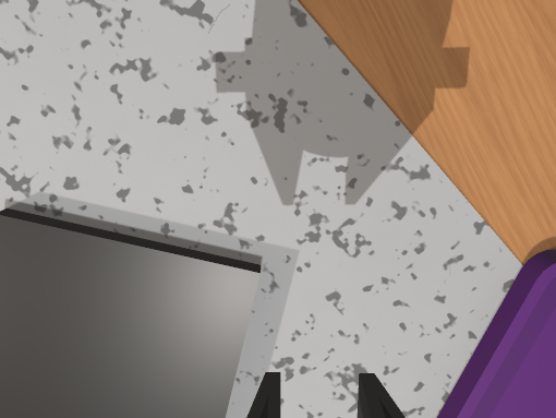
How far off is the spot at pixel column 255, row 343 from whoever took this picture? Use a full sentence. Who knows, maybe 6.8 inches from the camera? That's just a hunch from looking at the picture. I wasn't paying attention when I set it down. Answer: The camera sees the spot at pixel column 255, row 343 at a depth of 8.8 inches.
